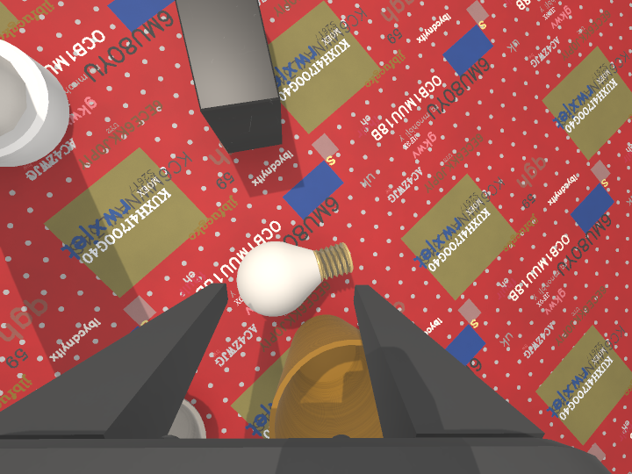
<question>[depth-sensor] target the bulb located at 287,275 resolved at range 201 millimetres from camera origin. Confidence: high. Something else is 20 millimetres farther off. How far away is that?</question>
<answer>Going by the figure you gave, it's 221 millimetres.</answer>
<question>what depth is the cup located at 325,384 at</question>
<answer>The camera is 263 millimetres from the cup located at 325,384.</answer>
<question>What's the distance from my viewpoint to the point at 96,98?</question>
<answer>247 millimetres.</answer>
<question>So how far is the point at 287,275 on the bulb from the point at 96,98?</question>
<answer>I get 274 millimetres.</answer>
